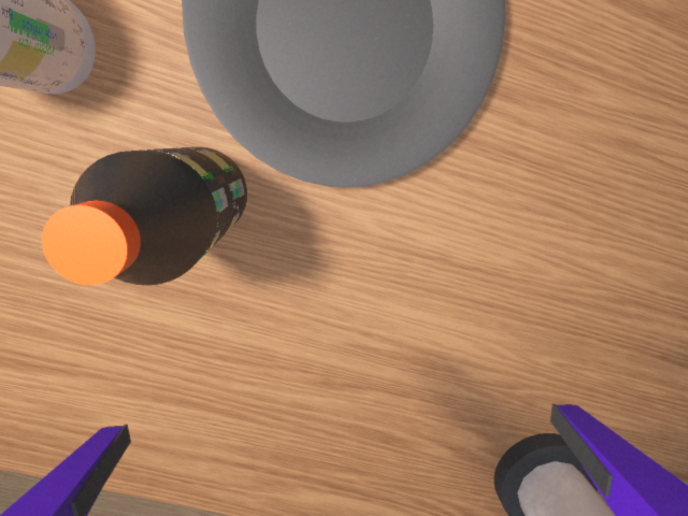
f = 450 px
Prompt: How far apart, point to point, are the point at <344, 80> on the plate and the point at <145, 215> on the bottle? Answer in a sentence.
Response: The segment joining the point at <344, 80> on the plate and the point at <145, 215> on the bottle has a length of 18.7 centimeters.

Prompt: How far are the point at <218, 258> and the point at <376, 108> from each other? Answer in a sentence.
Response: Between the point at <218, 258> and the point at <376, 108>, the distance is 16.4 centimeters.

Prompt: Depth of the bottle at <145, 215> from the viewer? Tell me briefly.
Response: The depth at the bottle at <145, 215> is 18.5 centimeters.

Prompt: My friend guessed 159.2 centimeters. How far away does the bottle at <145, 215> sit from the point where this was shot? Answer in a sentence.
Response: The bottle at <145, 215> has a depth from the camera of 18.5 centimeters.

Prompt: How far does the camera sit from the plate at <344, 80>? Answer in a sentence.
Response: Measured from the camera, the plate at <344, 80> is 31.3 centimeters away.

